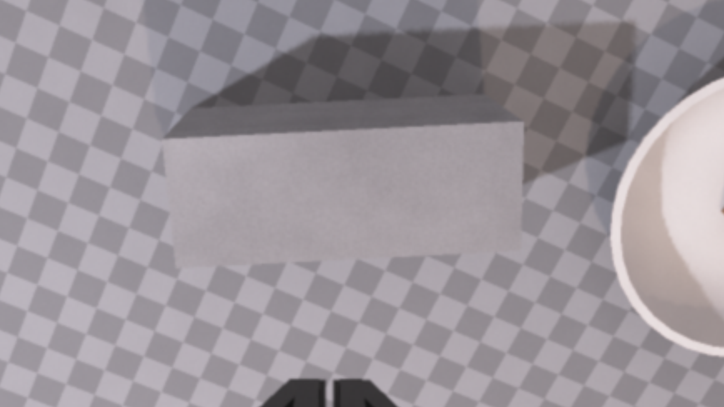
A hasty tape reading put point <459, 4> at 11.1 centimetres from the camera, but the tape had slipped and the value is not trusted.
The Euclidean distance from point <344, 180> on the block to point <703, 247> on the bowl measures 14.2 centimetres.
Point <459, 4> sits 26.1 centimetres from the camera.
